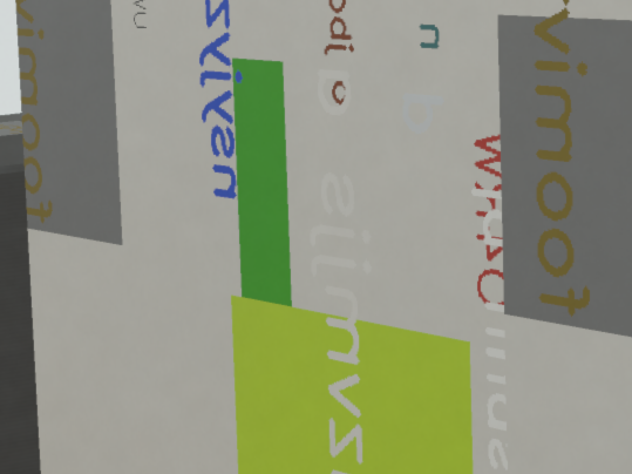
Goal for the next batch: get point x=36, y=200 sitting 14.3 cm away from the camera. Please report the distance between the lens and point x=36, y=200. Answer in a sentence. Measured from the camera, point x=36, y=200 is 23.4 cm away.
